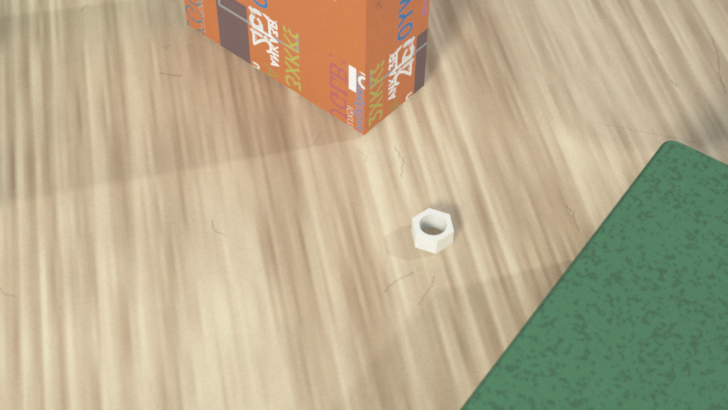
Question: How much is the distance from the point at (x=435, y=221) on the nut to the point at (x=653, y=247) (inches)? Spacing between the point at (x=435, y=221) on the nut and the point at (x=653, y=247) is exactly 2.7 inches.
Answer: 2.7 inches

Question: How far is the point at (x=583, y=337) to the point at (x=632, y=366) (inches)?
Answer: approximately 0.4 inches

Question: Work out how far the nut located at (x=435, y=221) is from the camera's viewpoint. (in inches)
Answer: approximately 12.6 inches

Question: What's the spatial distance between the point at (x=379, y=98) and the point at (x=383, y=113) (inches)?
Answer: approximately 0.3 inches

